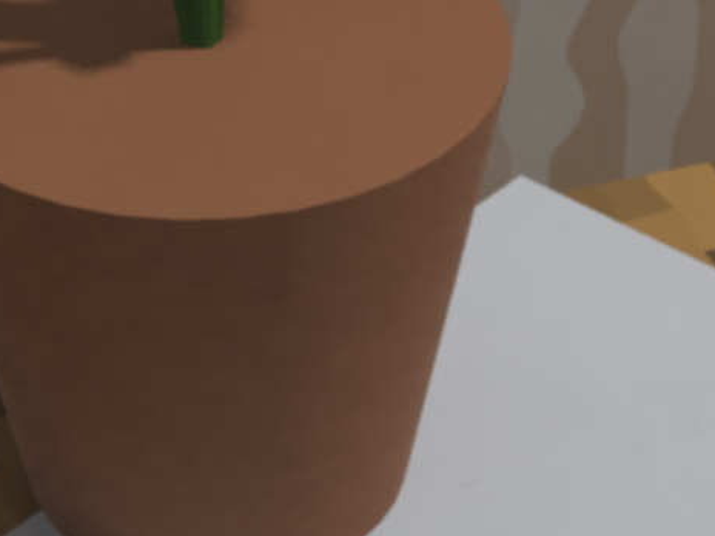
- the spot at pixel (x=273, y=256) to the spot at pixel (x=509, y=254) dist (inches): 6.3
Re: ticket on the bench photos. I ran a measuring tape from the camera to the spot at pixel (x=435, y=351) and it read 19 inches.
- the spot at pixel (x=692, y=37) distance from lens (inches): 31
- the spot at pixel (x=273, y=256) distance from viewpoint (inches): 16.5
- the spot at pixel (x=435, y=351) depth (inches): 19
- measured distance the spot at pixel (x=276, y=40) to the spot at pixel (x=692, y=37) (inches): 14.1
